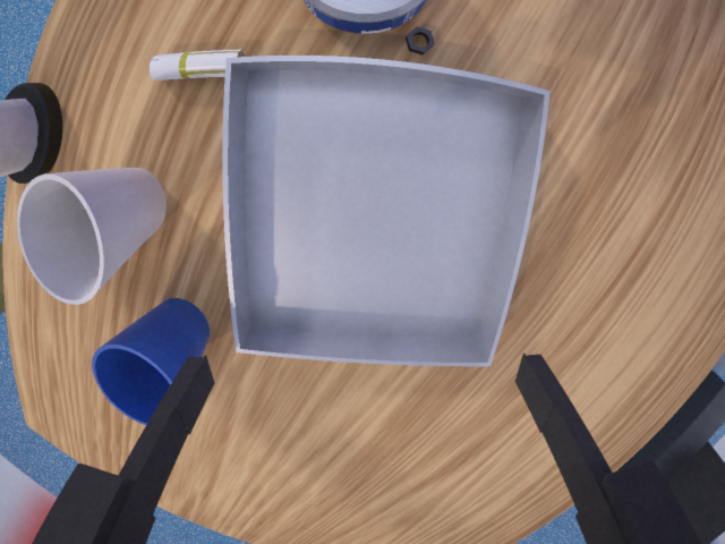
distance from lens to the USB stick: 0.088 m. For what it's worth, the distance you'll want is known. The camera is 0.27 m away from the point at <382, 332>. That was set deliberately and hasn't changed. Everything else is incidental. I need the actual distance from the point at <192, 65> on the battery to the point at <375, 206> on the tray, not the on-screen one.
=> 0.154 m
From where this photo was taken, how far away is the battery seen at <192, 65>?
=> The depth is 0.176 m.
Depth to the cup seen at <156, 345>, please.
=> 0.196 m from the camera.
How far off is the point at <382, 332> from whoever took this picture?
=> The camera is 0.27 m from the point at <382, 332>.
